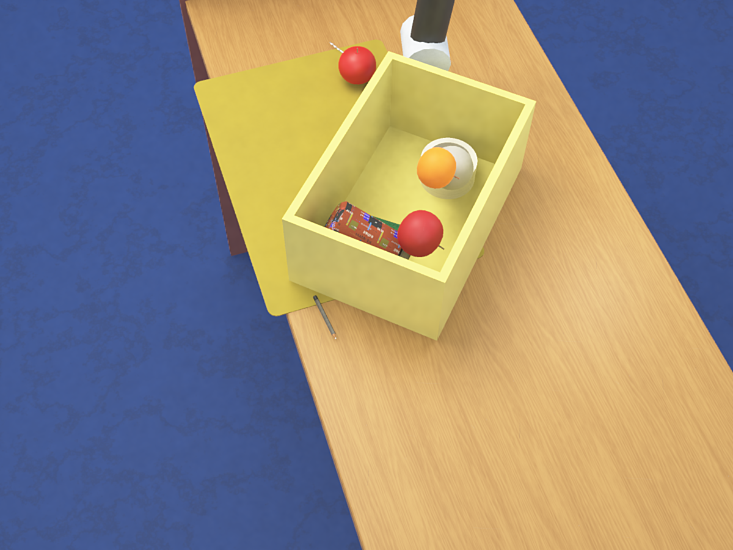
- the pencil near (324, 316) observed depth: 153 cm
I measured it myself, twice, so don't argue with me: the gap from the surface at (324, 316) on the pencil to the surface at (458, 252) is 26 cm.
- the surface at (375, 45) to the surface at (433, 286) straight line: 67 cm
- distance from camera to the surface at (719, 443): 144 cm
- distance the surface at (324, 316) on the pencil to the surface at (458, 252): 26 cm
